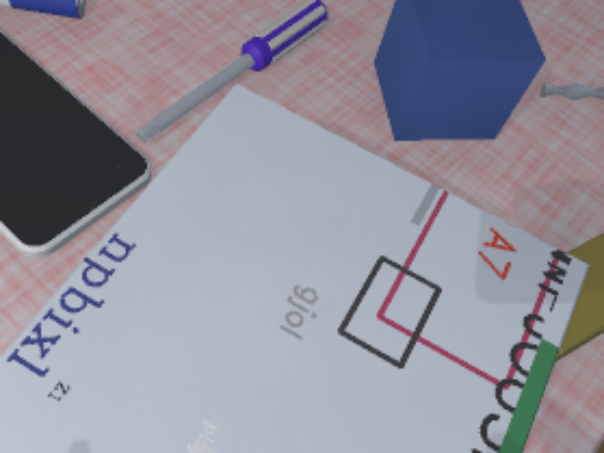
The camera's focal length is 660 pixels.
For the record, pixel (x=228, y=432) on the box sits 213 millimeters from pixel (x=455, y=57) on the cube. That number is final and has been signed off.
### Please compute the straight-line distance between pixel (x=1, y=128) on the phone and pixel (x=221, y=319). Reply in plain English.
Straight line: 185 millimeters.

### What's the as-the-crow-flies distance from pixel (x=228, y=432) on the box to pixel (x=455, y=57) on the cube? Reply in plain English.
It comes to 213 millimeters.

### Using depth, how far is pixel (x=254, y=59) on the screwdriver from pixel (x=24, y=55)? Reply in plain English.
Straight line: 118 millimeters.

